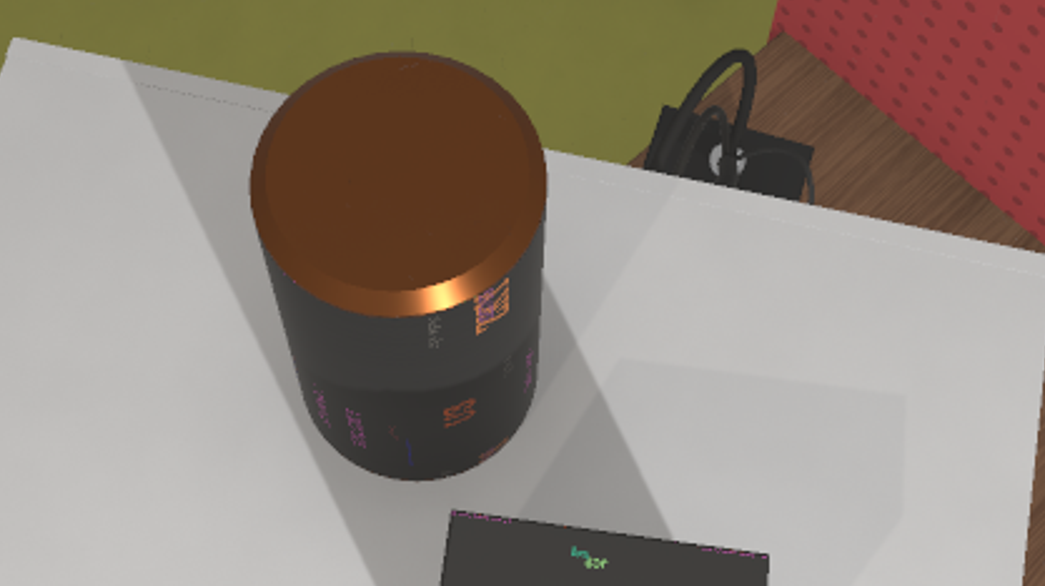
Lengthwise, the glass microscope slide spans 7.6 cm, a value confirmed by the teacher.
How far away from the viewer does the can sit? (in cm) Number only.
37.7
